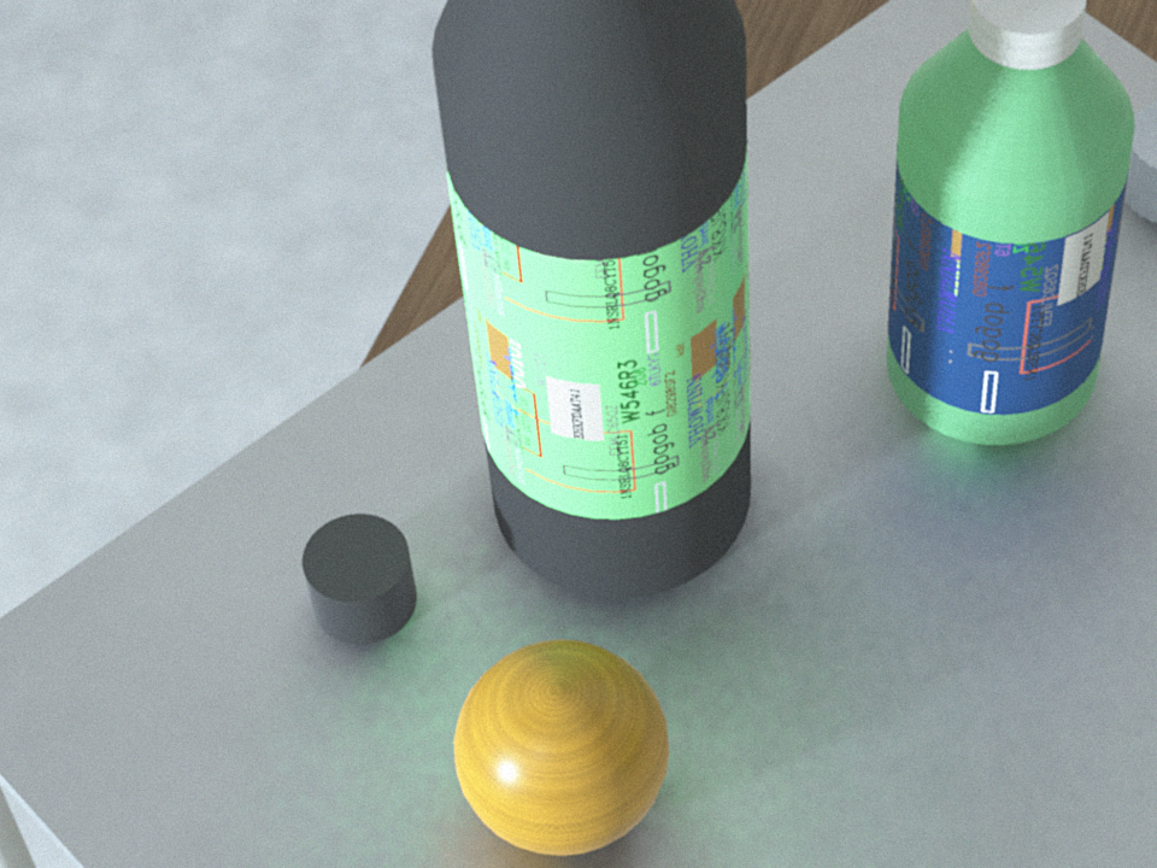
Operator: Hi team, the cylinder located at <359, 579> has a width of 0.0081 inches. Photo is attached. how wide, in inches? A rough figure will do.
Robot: It looks closer to 1 inch, so I'd double-check that 0.0081 inches.
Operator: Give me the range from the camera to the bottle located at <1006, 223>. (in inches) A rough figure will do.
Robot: About 30 inches from the camera.
